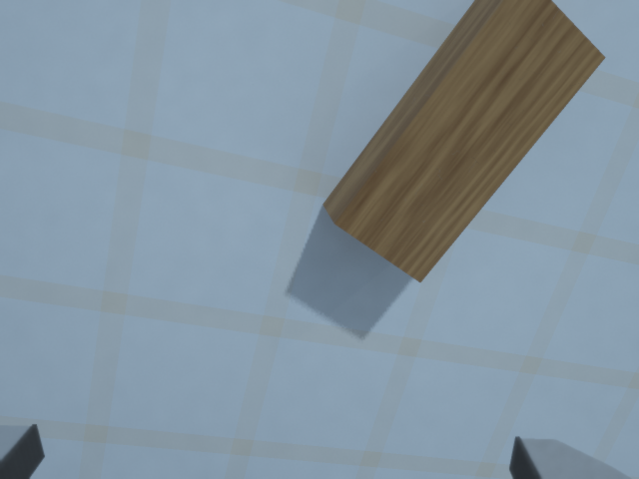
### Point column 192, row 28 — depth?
Point column 192, row 28 sits about 145 millimeters away.

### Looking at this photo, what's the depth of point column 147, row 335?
It's about 175 millimeters away.

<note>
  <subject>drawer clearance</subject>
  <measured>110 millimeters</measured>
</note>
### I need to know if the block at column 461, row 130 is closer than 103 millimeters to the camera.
nope

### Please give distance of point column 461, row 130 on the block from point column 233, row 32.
Close to 75 millimeters.

